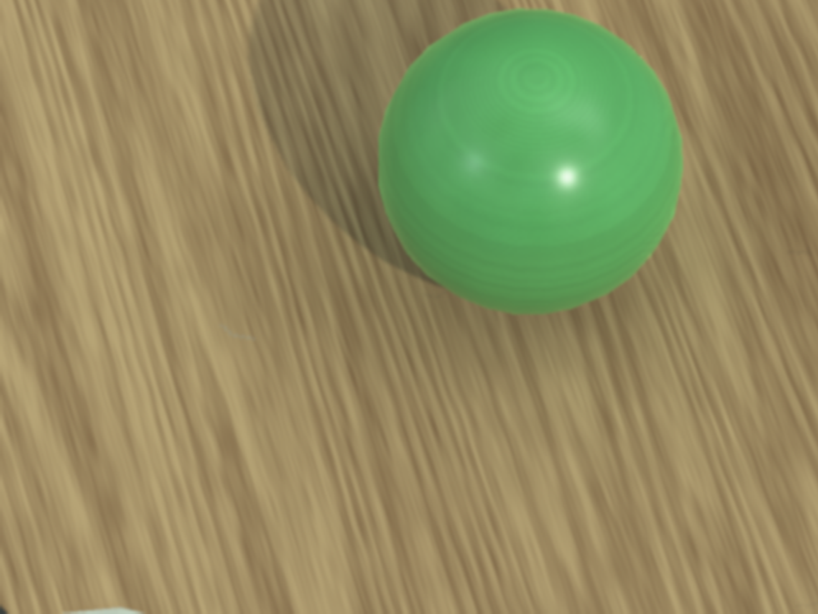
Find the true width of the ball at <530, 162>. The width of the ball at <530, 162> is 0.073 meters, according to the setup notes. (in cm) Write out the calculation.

Physical size ≈ 7.3 cm (your figure)
So the width is 7.3 cm.
